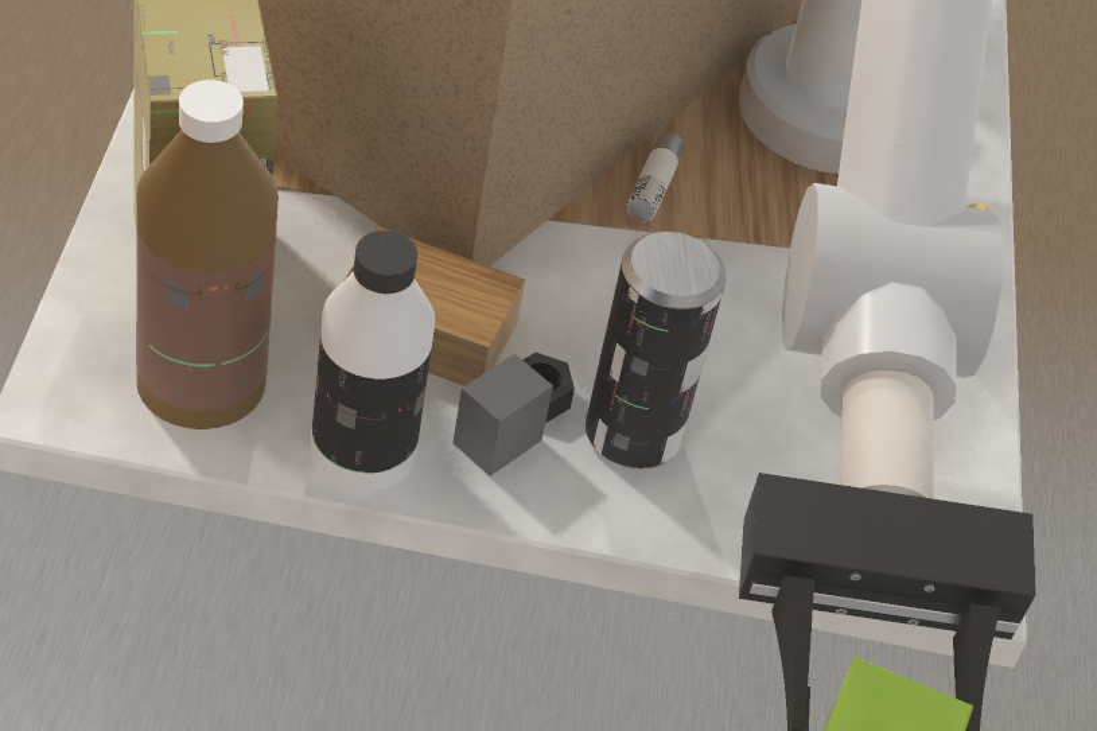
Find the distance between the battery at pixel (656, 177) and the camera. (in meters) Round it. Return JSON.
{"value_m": 1.29}
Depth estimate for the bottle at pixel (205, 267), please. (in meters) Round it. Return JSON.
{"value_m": 1.04}
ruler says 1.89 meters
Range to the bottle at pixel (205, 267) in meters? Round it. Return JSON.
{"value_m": 1.89}
